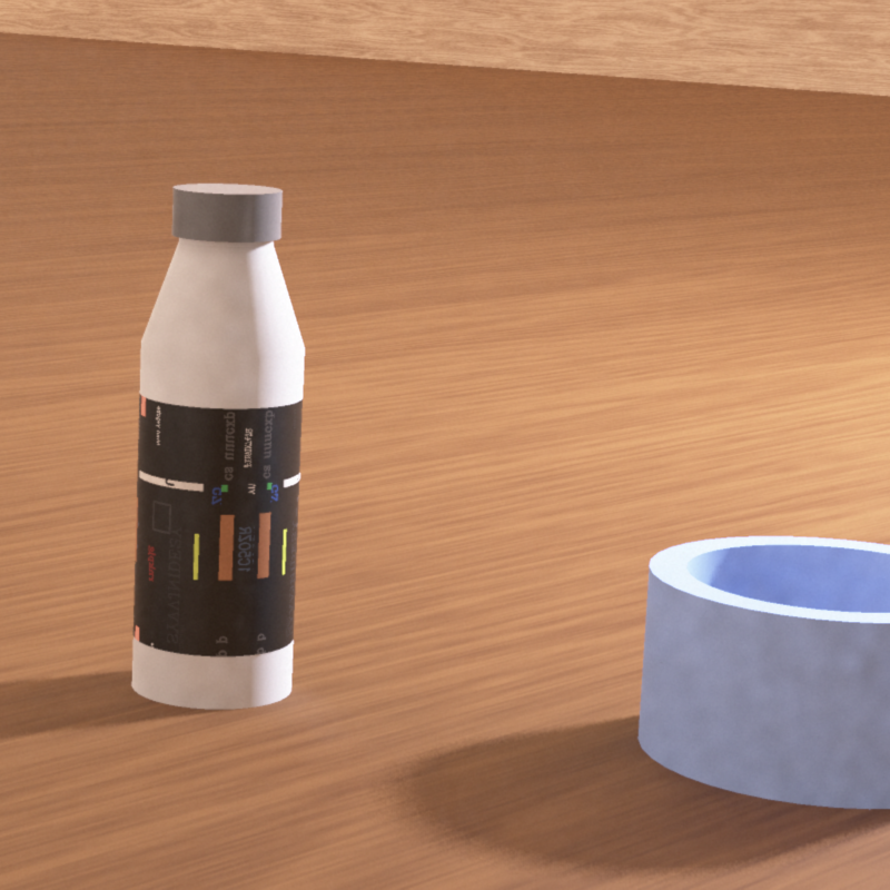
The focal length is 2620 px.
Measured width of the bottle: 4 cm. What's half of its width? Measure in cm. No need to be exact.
2 cm.
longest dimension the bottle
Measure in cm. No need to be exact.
About 13 cm.
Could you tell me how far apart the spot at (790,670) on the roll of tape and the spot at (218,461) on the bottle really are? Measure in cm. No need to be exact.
About 15 cm.
